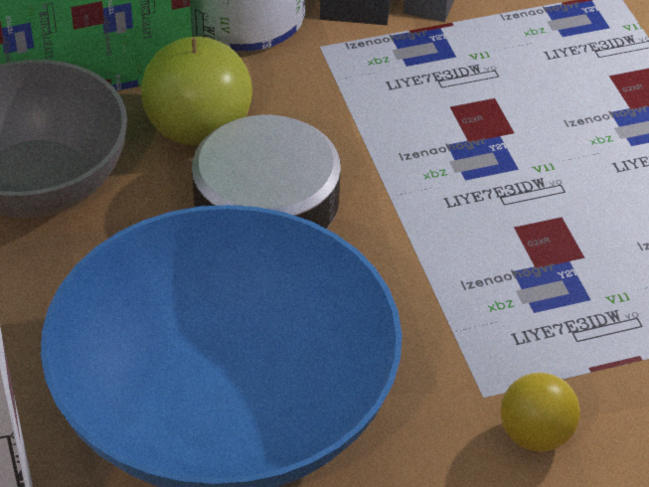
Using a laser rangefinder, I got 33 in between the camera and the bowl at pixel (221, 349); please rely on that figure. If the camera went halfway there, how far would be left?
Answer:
16.5 in.
